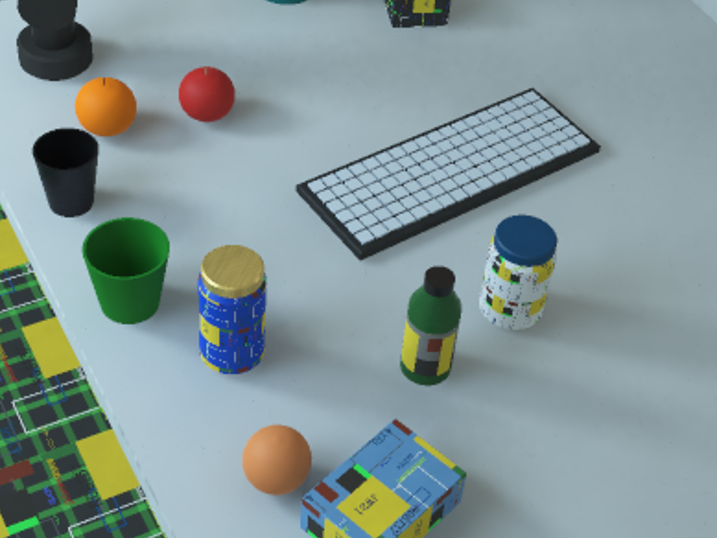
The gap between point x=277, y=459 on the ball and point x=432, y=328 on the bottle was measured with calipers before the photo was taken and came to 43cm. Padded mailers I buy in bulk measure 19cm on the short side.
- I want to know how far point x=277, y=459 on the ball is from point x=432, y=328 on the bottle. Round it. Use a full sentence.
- Taking depth into account, point x=277, y=459 on the ball and point x=432, y=328 on the bottle are 43cm apart.
